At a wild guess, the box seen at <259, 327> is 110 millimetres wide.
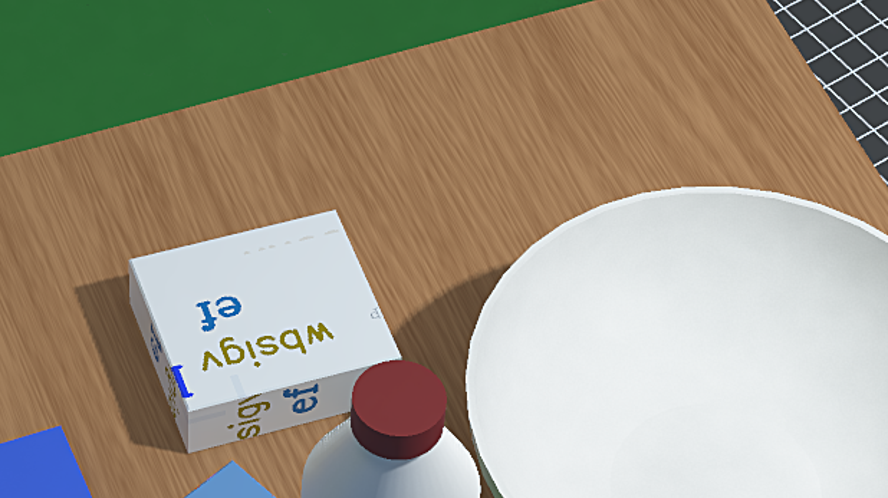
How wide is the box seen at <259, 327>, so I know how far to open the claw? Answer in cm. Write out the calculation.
Distance from the camera ≈ 110.9 cm
Edges: (151, 358), (375, 300)
Apparent size = √((375 − 151)² + (358 − 300)²) = 231 px
Focal length ≈ 2920 px
True size = distance from the camera × apparent size ÷ focal length = 110.9 × 231 ÷ 2920 = 8.8 cm
